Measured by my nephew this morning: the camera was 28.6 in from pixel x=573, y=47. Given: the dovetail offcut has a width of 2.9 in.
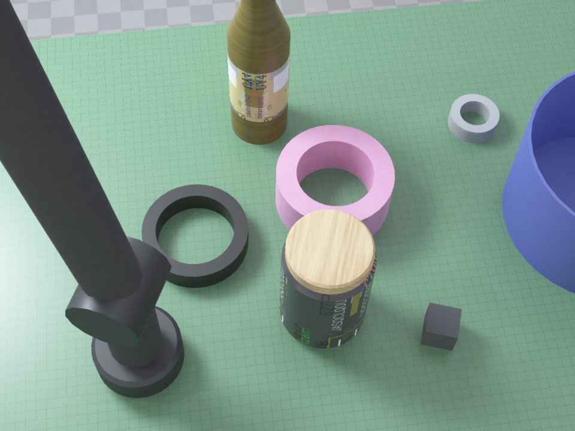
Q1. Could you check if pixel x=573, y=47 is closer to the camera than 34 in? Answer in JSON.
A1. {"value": true}

